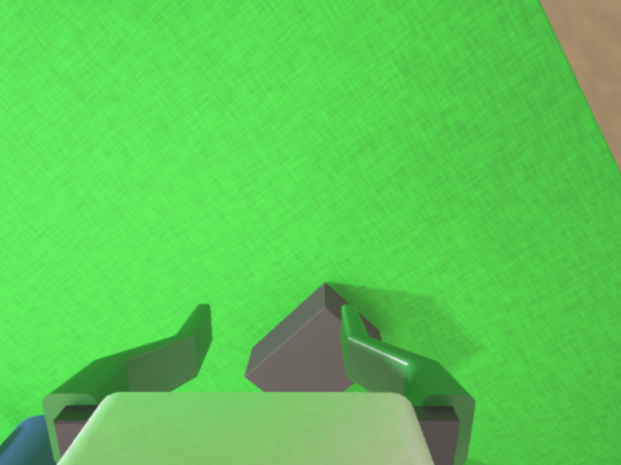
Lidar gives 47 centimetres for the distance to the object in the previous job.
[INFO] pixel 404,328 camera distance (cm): 26
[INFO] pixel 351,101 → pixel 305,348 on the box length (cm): 14
